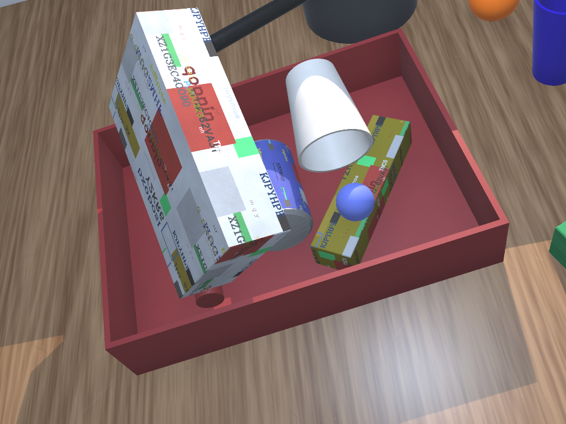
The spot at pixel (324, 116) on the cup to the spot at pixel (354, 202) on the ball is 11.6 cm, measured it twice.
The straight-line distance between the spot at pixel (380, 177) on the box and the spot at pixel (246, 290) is 24 cm.
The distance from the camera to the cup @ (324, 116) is 78 cm.
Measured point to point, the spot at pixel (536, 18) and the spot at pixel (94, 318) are 74.5 cm apart.
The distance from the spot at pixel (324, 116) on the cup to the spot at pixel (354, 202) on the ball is 11.6 cm.
